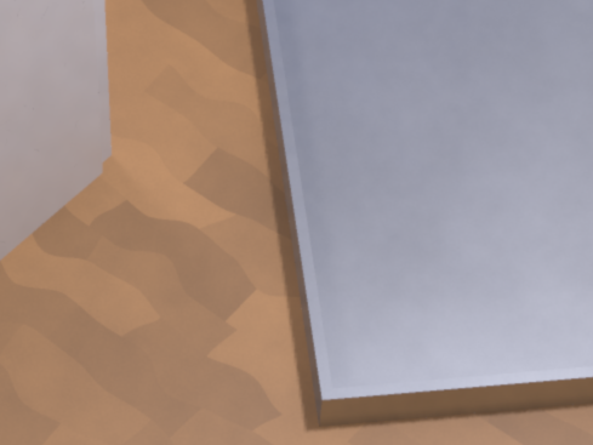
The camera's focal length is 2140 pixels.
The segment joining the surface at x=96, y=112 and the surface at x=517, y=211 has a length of 6.9 inches.
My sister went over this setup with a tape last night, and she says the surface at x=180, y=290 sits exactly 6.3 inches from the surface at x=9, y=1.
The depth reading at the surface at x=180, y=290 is 33.3 inches.
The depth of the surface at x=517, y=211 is 34.2 inches.
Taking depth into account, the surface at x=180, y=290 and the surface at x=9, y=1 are 6.3 inches apart.
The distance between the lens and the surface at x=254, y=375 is 32.5 inches.
